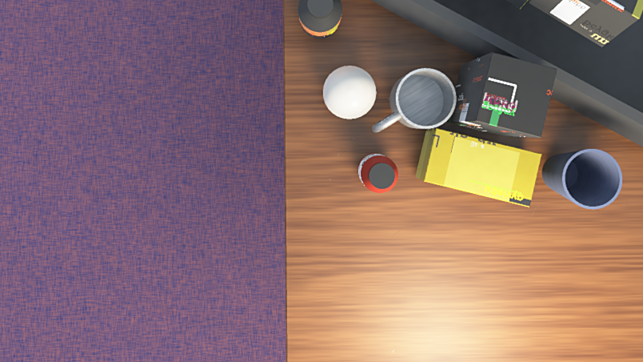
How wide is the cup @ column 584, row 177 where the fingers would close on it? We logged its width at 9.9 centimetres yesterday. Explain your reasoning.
Physical span ≈ 9.9 cm (as stated)
Answer: 9.9 cm
